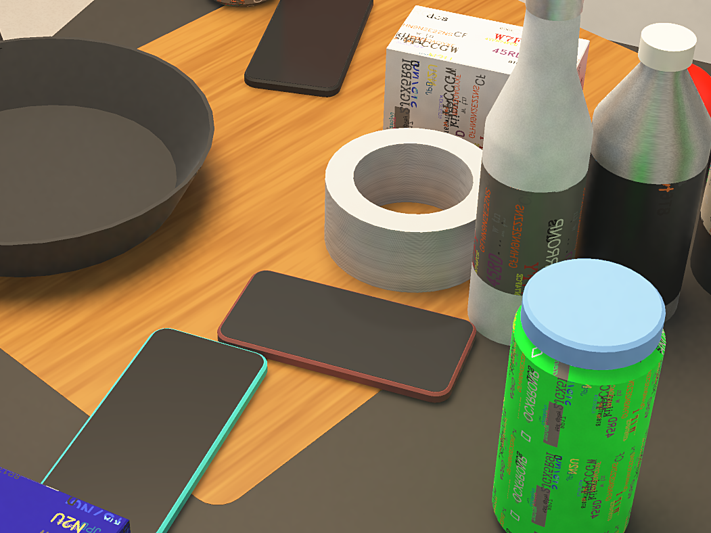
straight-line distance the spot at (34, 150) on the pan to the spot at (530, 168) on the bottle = 387 millimetres
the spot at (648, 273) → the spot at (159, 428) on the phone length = 299 millimetres
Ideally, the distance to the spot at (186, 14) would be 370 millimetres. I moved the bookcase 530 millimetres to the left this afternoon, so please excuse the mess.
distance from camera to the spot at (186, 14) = 1192 millimetres
